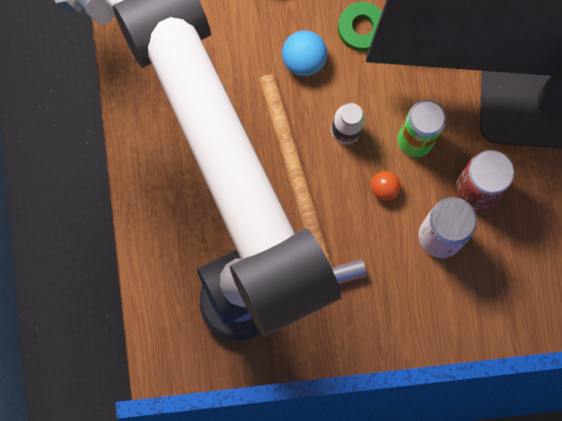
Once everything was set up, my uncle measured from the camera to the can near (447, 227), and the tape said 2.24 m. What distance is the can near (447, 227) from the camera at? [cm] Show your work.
Depth ~ 224.0 cm (from the question)
Answer: 224.0 cm
